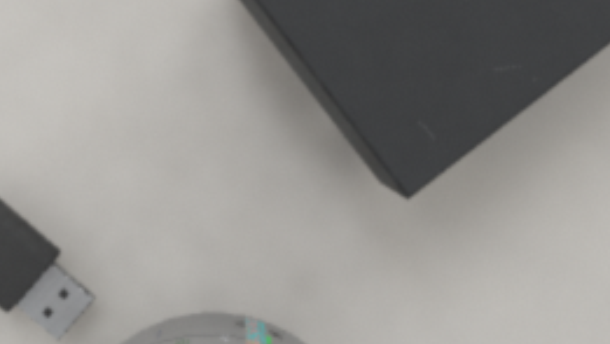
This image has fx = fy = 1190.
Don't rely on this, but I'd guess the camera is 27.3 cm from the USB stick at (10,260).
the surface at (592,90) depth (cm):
26.3
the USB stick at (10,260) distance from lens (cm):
24.9
